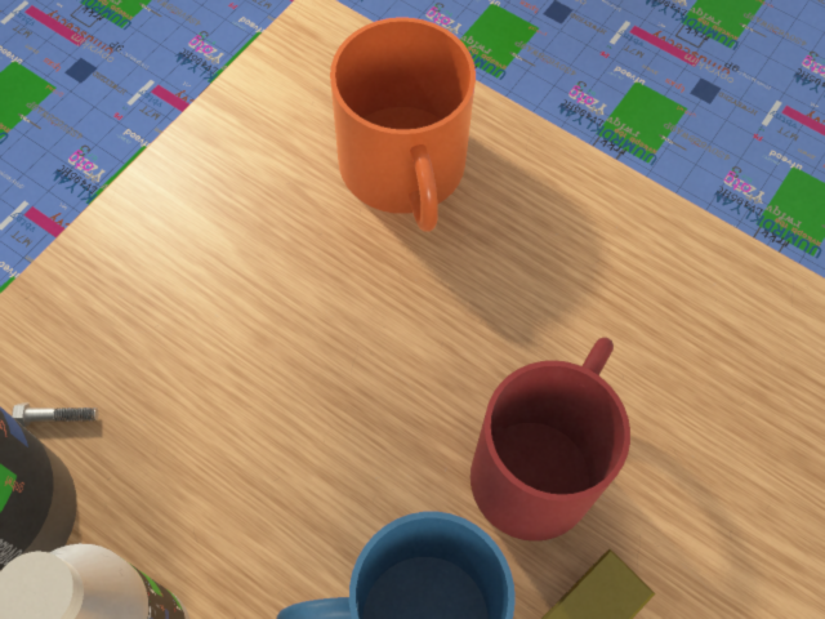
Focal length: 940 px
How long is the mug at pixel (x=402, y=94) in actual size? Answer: About 11.8 cm
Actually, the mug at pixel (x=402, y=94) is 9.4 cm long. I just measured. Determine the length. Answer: 9.4 cm
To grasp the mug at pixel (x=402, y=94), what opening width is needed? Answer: About 6.4 cm
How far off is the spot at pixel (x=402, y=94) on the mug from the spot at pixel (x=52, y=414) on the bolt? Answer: About 23.7 cm
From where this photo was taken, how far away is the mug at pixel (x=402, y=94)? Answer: About 49.8 cm
